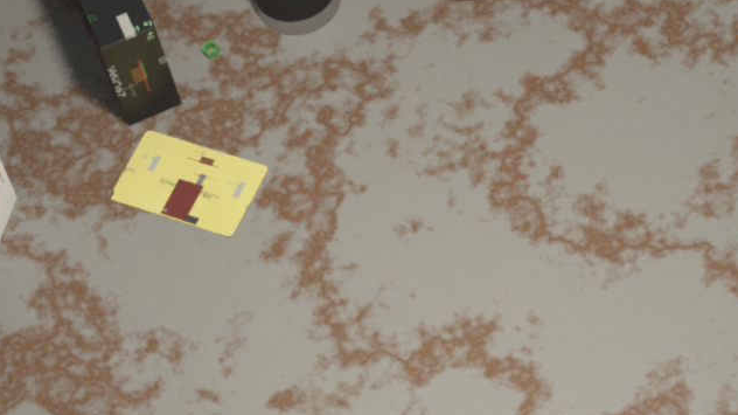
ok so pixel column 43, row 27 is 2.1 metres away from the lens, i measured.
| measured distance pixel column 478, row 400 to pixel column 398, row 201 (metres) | 0.15 |
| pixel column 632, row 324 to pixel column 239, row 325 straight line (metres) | 0.24 |
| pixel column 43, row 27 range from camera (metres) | 2.1 |
